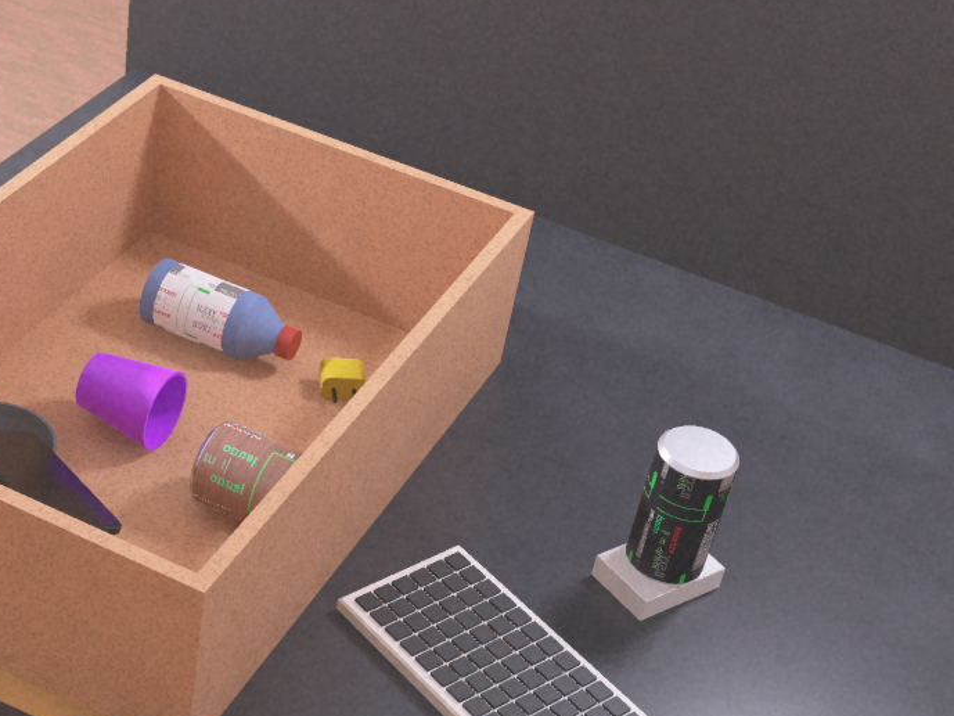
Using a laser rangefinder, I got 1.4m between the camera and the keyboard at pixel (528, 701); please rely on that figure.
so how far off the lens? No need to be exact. 1.4m
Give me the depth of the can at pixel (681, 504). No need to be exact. 1.5m
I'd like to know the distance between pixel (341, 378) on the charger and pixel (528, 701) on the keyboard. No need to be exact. 0.4m
